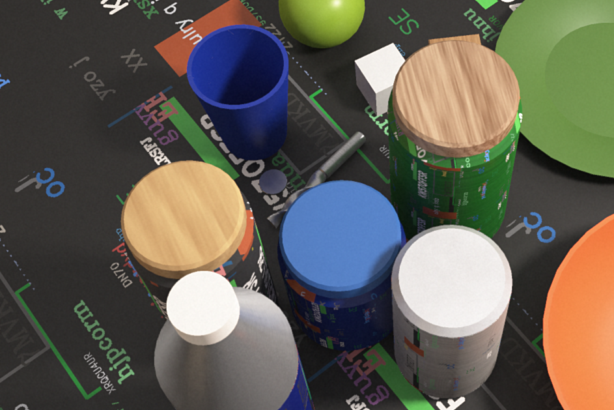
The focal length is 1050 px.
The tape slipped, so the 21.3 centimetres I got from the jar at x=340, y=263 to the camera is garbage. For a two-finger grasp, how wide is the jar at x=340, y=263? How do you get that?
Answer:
Depth ≈ 60.9 cm
Edge pixels: (277, 255), (391, 272)
Span in pixels = sqrt((391 - 277)^2 + (272 - 255)^2) = 115 px
True span = depth * span in pixels / focal length = 60.9 * 115 / 1050 = 6.7 cm
